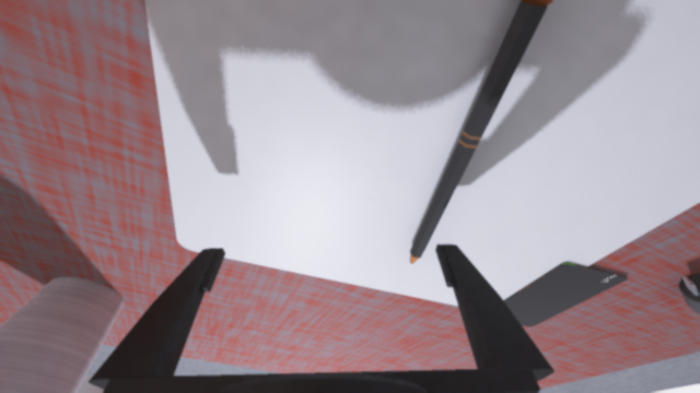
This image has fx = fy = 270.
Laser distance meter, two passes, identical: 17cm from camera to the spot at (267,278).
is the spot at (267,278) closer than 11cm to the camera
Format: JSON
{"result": false}
